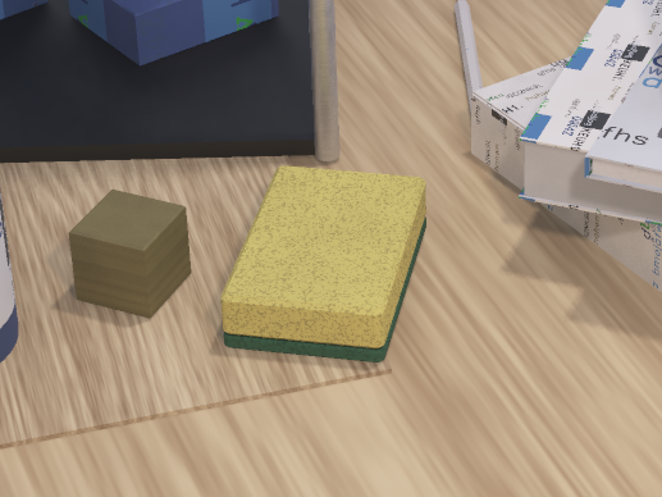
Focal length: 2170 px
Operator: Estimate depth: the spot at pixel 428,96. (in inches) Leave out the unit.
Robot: 39.7
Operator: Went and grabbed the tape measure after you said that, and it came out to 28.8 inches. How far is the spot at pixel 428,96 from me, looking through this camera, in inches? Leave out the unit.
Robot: 28.8
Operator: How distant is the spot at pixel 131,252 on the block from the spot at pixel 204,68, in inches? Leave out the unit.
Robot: 5.4
